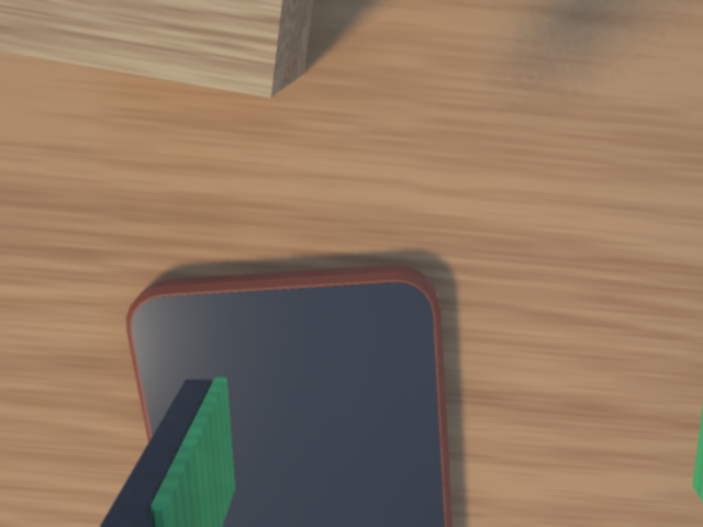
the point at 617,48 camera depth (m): 0.164
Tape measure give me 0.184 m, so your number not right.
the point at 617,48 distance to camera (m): 0.184
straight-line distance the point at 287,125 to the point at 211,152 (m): 0.021
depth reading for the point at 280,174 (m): 0.199
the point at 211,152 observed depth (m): 0.198
